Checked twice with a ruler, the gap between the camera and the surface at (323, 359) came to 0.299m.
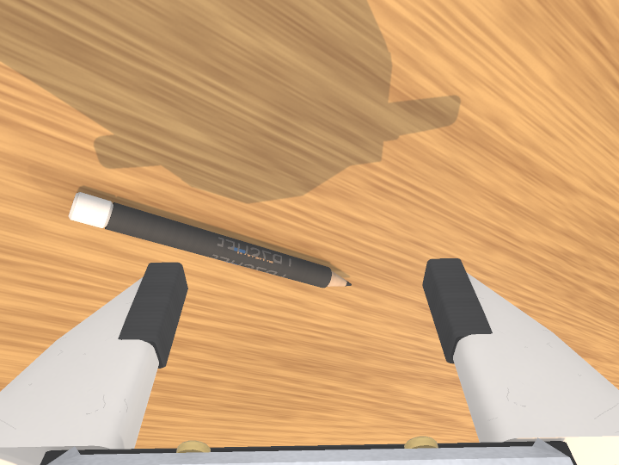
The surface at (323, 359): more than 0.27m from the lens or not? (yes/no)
yes
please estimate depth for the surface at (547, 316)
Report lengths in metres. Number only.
0.334
